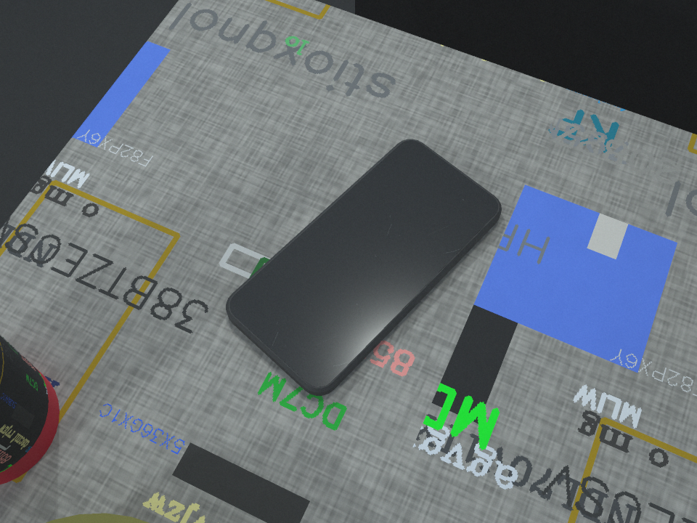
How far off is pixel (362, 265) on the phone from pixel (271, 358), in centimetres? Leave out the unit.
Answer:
6.4
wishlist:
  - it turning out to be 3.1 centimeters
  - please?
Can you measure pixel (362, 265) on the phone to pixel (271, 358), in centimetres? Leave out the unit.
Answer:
6.4
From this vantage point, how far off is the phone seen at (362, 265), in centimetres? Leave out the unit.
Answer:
37.5
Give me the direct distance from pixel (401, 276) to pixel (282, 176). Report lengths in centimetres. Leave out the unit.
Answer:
8.9
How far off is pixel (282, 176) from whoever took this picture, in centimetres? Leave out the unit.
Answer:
40.8
